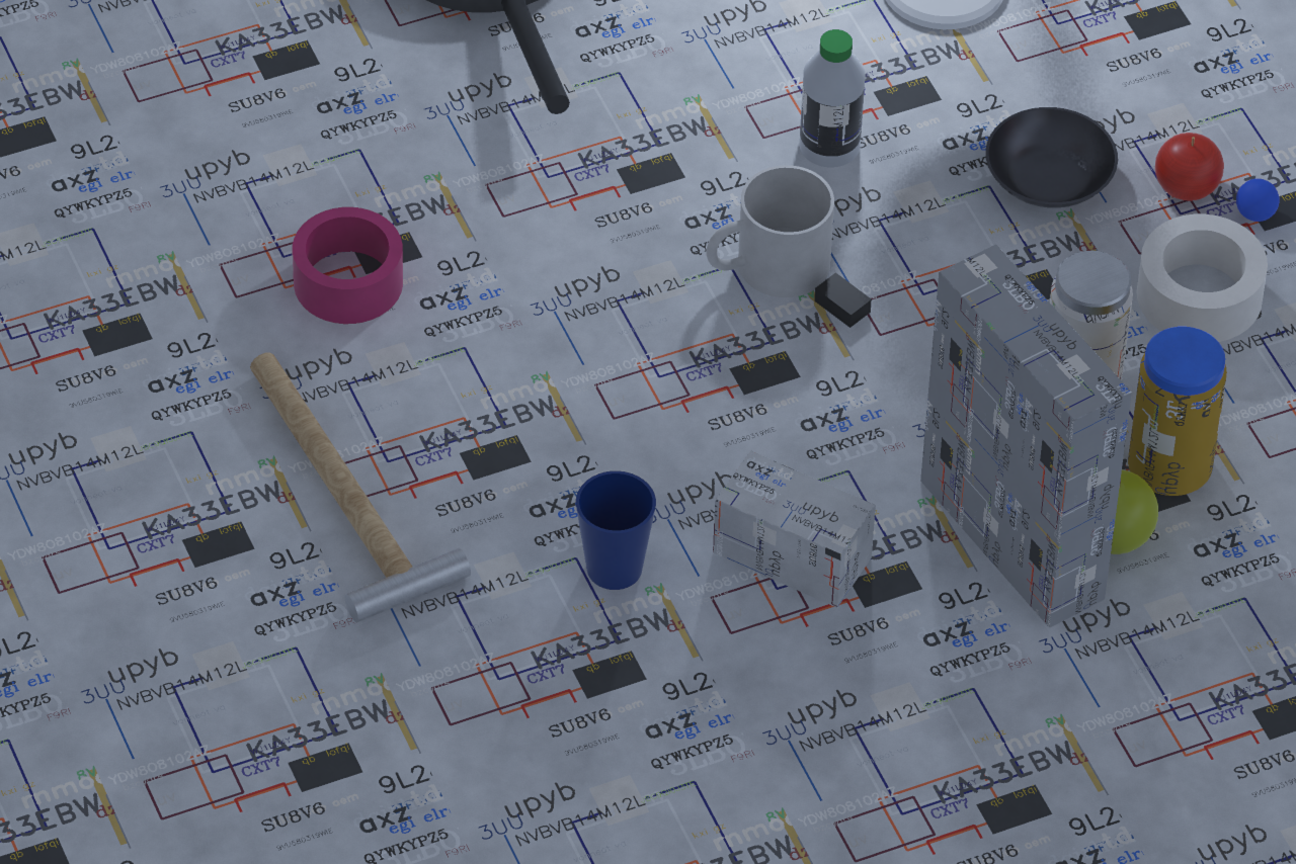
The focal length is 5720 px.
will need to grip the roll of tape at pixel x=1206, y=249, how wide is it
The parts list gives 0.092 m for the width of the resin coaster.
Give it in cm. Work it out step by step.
Depth ≈ 518.8 cm
Edge pixels: (1140, 266), (1263, 285)
Size in pixels = √((1263 - 1140)² + (285 - 266)²) = 124 px
Real size = depth × size in pixels / focal length = 518.8 × 124 / 5720 = 11.2 cm
